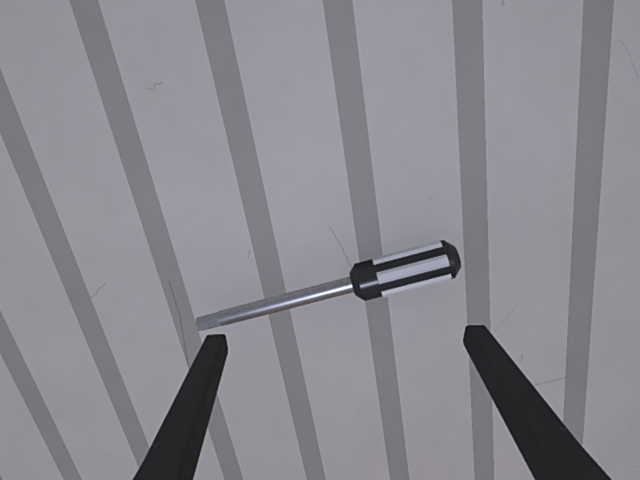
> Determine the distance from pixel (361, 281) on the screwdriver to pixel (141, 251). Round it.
0.09m
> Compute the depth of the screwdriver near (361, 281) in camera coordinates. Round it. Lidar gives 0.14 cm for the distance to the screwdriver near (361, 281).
I think there's been a mix-up: it looks like 0.14m, not 0.14 cm.
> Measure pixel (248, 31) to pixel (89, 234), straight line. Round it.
0.1m
